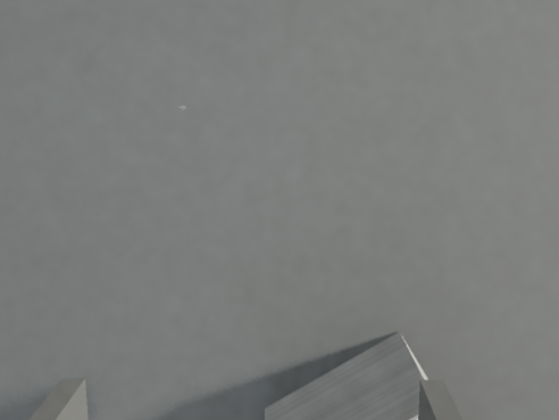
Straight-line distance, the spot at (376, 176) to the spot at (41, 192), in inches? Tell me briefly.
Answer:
About 4.1 in apart.
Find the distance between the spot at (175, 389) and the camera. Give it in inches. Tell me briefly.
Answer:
Around 8.6 in.
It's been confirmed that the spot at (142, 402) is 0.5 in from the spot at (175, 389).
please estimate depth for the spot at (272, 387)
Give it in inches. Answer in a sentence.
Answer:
It's 9.1 in away.
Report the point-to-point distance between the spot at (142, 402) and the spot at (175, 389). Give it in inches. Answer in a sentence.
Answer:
The answer is 0.5 in.
